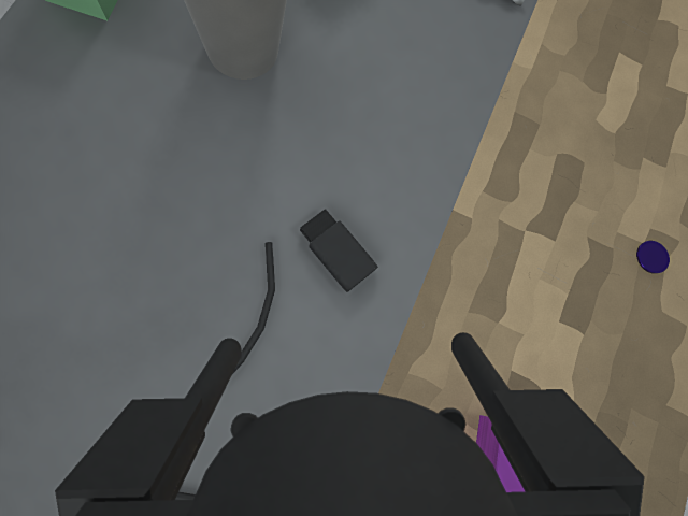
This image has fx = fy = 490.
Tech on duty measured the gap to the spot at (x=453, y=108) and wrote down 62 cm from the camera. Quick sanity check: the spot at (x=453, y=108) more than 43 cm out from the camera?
Yes.
